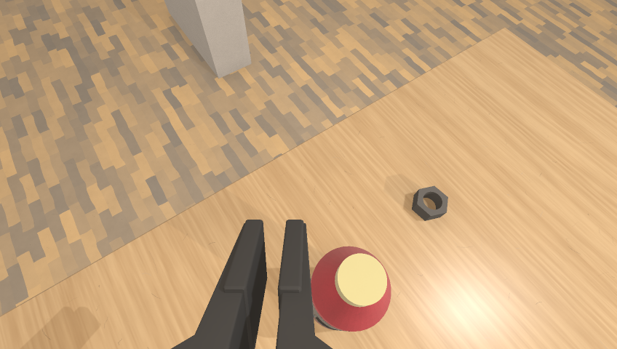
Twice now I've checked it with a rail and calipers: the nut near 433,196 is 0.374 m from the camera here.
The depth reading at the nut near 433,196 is 0.374 m.
